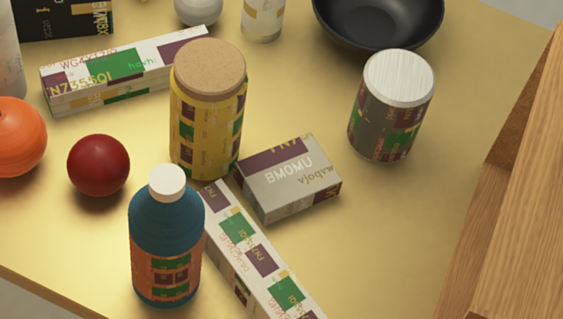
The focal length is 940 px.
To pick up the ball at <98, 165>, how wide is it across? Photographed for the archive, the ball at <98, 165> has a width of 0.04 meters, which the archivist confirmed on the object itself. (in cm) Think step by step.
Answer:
True span ≈ 4.0 cm (your figure)
There's nothing to calculate: the width is 4.0 cm.
